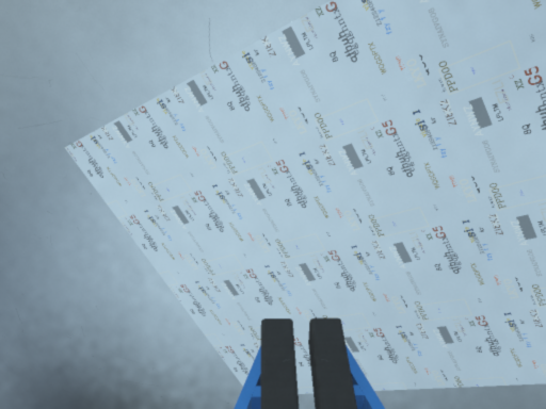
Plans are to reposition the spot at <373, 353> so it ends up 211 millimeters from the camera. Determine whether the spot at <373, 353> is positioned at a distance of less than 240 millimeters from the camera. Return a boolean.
False
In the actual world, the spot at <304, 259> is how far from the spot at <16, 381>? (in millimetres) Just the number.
394
